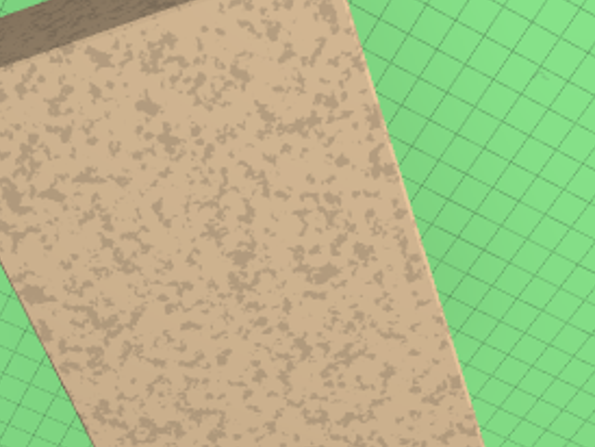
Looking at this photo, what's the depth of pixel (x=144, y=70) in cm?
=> 21.5cm
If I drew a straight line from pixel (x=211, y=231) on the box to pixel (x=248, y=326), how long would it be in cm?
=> 2.6cm
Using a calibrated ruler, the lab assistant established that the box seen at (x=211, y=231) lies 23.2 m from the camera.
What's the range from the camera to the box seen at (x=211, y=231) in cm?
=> About 23.2cm, going by the photo. Is 23.2 m a typo?
